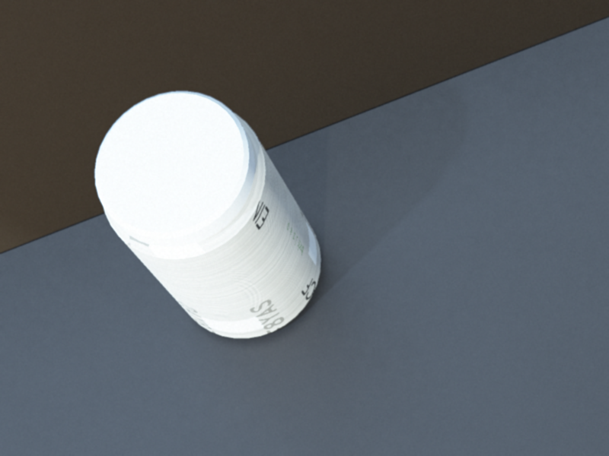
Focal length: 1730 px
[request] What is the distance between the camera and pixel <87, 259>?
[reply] About 0.94 metres.
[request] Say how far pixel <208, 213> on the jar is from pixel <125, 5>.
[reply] About 0.618 metres.
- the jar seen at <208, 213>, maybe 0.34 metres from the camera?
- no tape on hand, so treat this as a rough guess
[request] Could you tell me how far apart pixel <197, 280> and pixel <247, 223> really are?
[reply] About 0.044 metres.
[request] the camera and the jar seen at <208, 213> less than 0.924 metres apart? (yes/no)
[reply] Yes.
